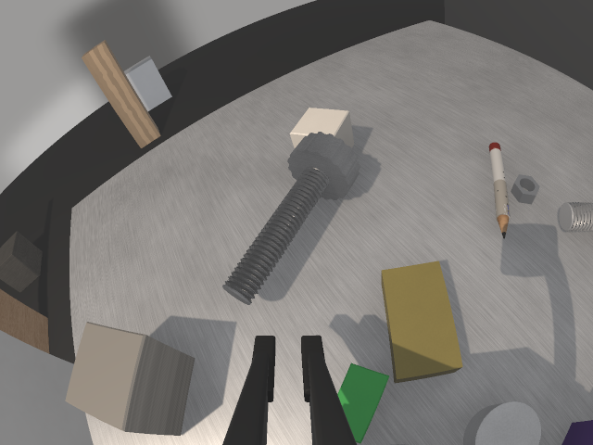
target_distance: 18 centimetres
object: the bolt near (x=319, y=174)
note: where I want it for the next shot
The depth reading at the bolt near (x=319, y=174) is 20 centimetres.
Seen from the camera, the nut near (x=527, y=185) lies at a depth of 18 centimetres.
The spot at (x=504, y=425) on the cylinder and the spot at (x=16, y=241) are 260 centimetres apart.
